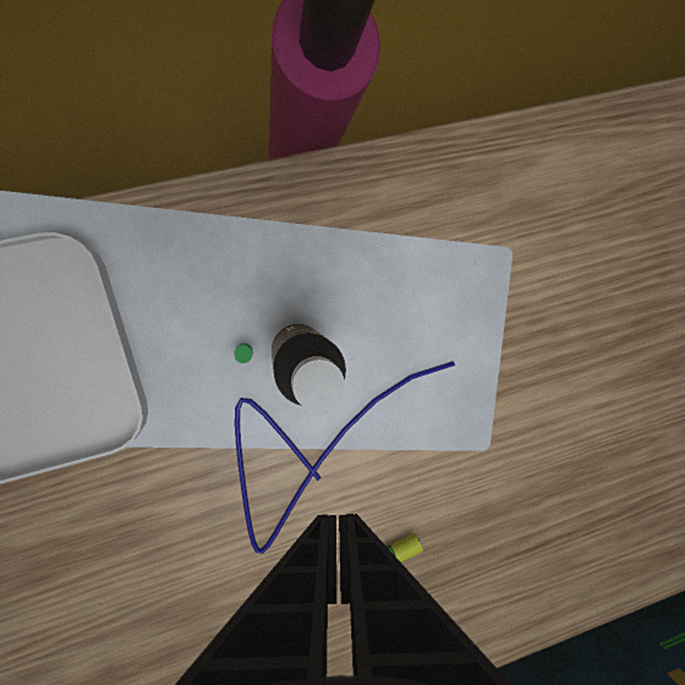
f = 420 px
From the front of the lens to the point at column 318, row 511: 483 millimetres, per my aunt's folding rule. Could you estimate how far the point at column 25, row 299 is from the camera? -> 400 millimetres
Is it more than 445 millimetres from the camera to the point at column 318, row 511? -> yes
